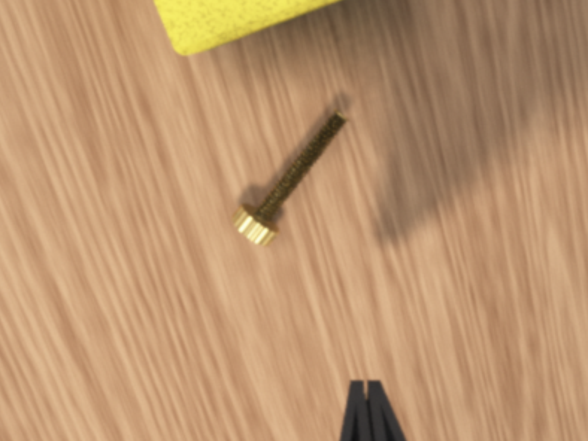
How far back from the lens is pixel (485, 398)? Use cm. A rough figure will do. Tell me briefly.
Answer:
22 centimetres or so.
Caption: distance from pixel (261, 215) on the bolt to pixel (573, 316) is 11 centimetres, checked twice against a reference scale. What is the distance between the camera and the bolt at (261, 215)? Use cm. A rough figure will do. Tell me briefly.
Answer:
That's 19 centimetres.
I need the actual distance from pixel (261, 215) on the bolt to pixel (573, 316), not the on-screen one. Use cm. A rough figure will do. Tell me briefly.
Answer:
The answer is 11 centimetres.
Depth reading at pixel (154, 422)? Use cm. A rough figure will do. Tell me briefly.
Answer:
22 centimetres from the camera.
